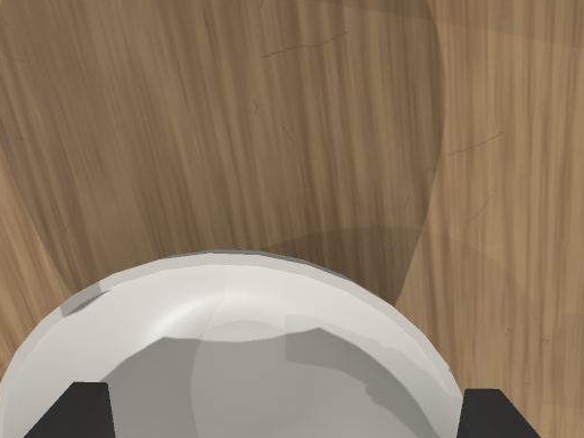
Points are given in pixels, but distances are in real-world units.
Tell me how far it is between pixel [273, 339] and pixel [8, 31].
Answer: About 14 cm
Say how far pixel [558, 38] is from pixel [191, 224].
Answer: About 13.9 cm
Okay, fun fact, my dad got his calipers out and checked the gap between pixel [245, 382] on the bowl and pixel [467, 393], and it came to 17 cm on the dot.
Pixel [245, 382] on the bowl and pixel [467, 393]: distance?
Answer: 17 cm
